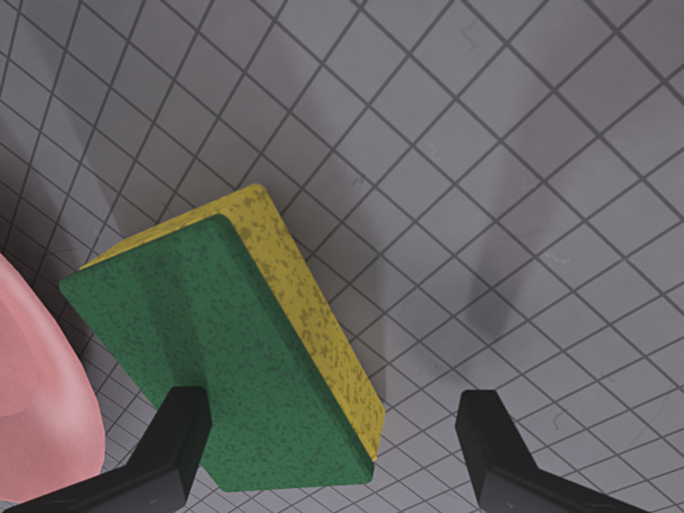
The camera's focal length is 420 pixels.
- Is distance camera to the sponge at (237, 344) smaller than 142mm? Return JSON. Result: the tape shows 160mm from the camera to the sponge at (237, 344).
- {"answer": false}
